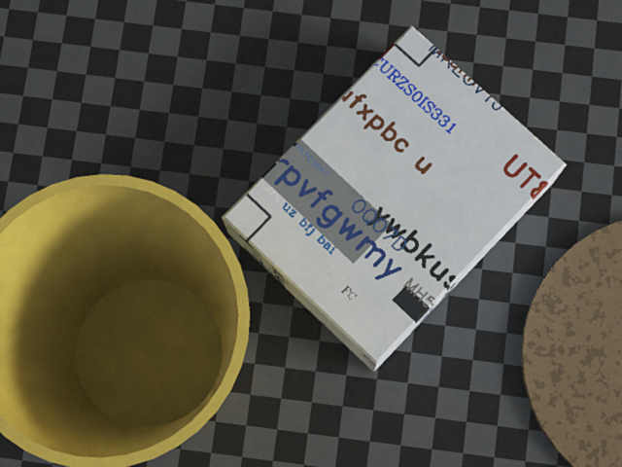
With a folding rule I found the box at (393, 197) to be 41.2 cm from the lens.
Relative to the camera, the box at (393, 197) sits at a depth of 41.2 cm.
